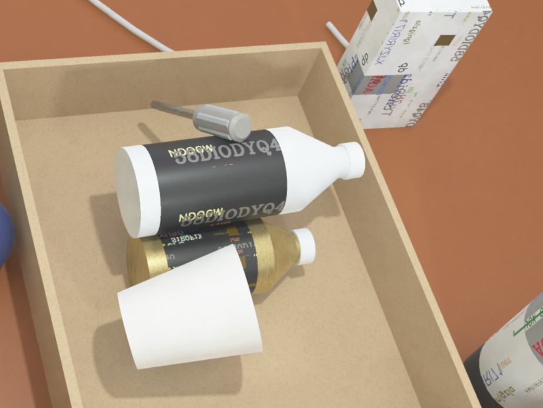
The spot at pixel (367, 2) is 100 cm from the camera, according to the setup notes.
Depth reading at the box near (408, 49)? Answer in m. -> That's 0.81m.
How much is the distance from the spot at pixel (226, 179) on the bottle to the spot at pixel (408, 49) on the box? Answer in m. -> Straight line: 0.22m.
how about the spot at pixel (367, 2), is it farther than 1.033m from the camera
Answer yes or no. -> no
